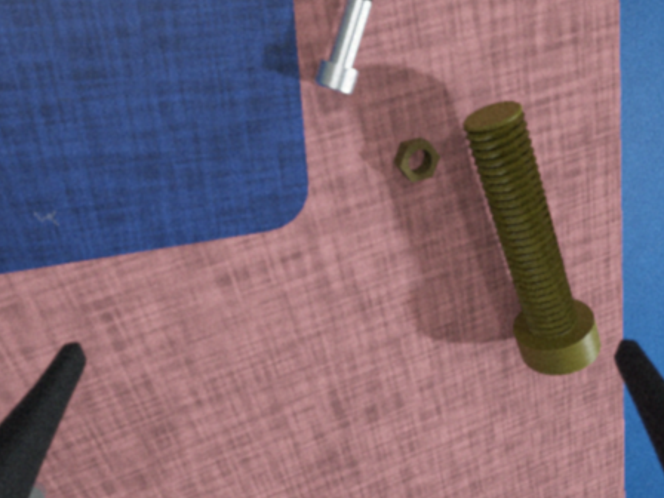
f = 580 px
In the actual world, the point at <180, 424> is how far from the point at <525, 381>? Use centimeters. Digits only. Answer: 14.6
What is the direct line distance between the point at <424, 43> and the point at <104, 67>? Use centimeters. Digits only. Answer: 9.7
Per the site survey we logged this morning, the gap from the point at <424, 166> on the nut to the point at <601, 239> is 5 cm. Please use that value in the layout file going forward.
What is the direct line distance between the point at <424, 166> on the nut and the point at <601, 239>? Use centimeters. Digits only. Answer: 5
